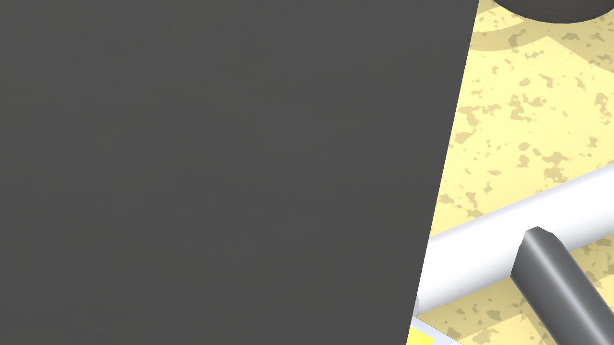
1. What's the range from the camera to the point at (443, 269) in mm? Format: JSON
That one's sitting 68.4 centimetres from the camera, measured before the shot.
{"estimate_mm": 684}
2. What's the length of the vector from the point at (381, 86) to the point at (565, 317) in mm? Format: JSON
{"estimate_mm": 257}
